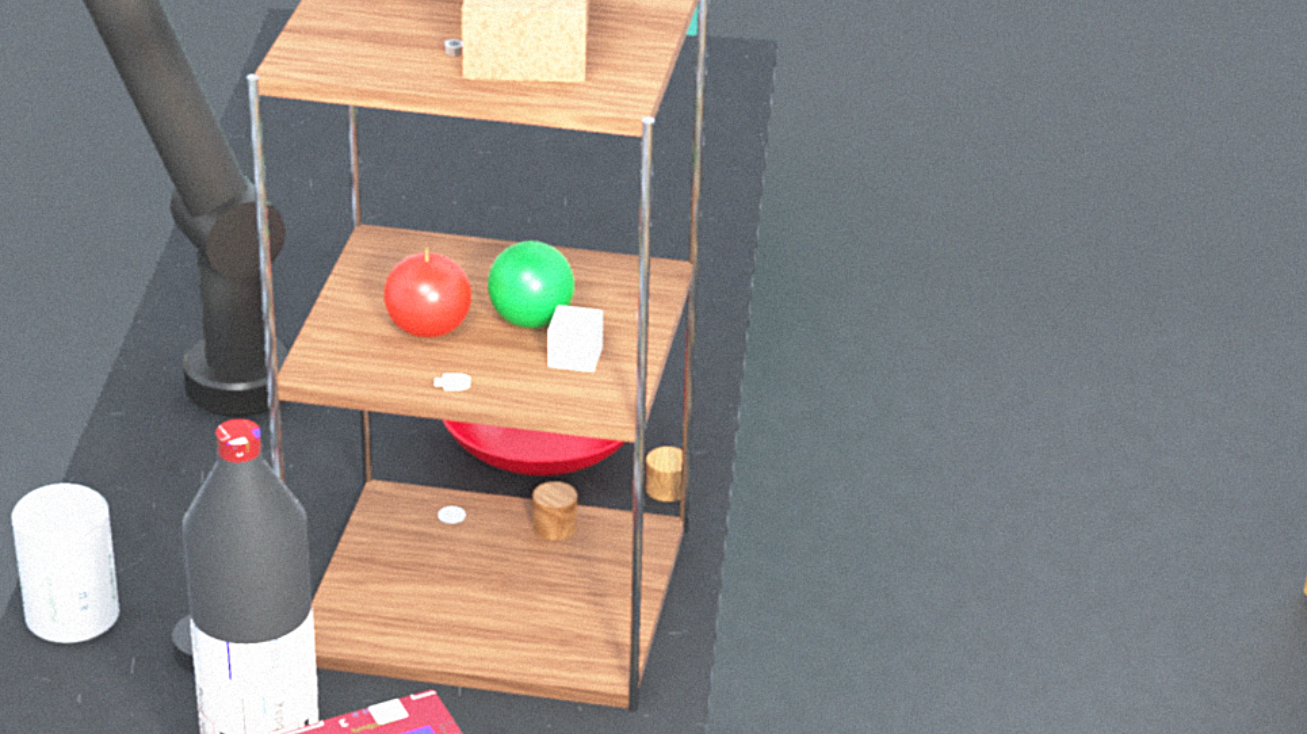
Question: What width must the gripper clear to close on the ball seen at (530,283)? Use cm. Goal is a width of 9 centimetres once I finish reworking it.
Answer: ~6 centimetres

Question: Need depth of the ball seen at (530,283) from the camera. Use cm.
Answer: ~215 centimetres

